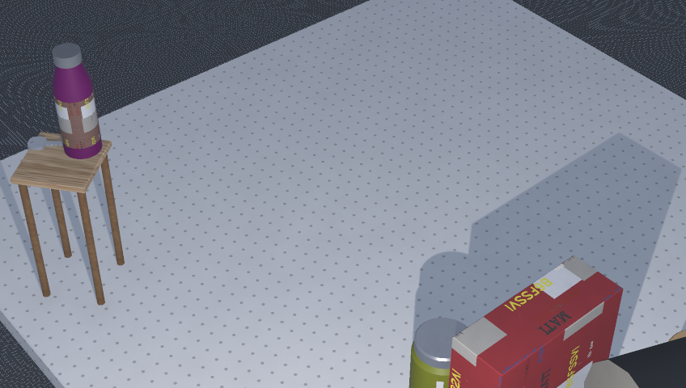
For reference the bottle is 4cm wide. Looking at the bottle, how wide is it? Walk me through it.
Real size = 4.0 cm (your figure)
There's nothing to calculate: the width is 4.0 cm.
